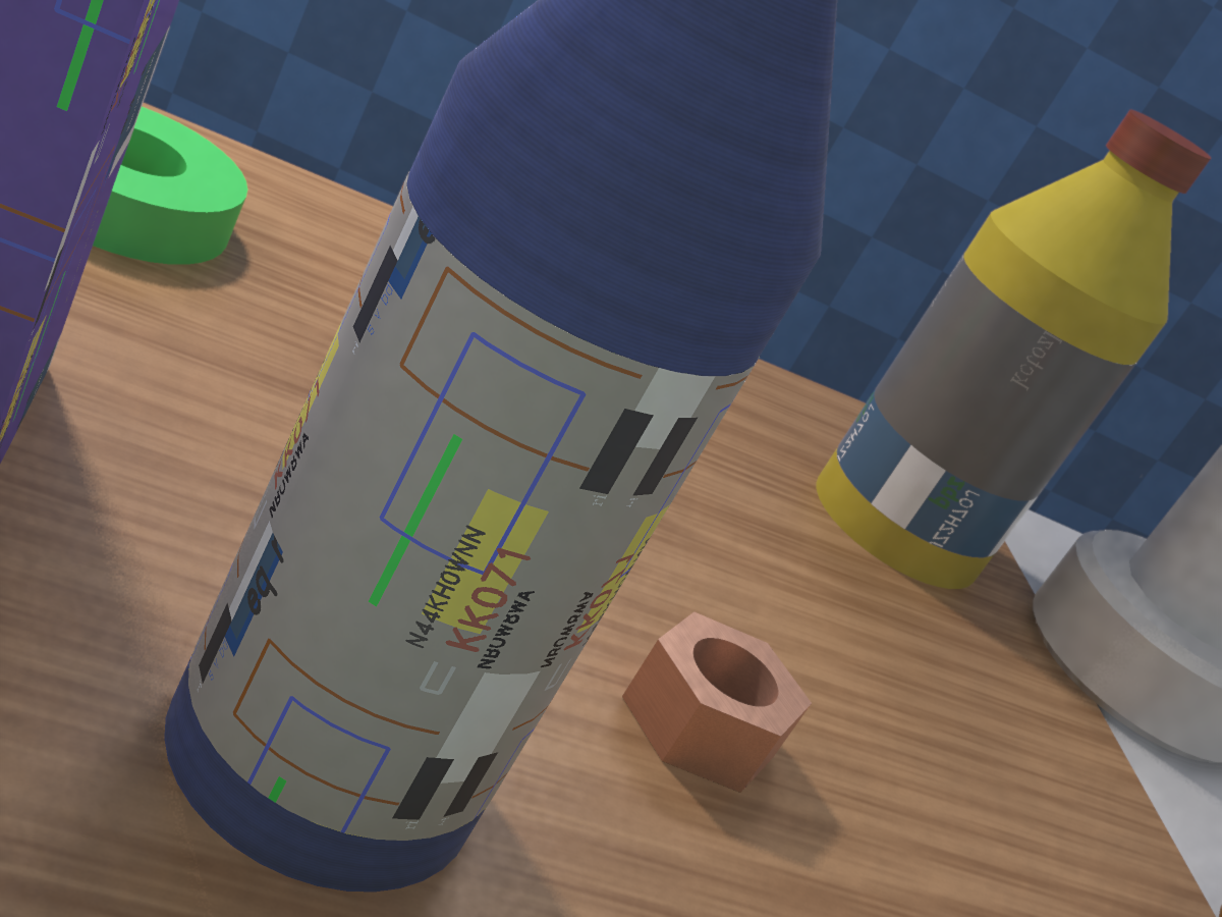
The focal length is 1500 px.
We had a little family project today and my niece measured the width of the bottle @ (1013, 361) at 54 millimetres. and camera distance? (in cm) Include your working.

Physical span ≈ 5.4 cm (as stated)
Endpoints: (941, 288), (1108, 399)
Span in the image = √((1108 - 941)² + (399 - 288)²) = 201 px
Depth = focal length × physical span / span in the image = 1500 × 5.4 / 201 = 40.3 cm
